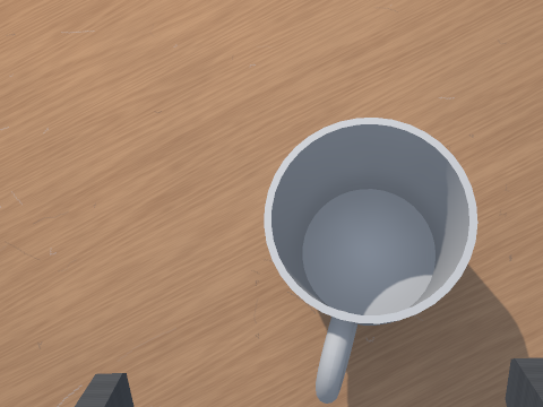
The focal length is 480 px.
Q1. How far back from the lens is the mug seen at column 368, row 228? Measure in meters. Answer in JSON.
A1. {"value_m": 0.281}

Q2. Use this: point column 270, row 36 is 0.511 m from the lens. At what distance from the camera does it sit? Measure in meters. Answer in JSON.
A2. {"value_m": 0.511}

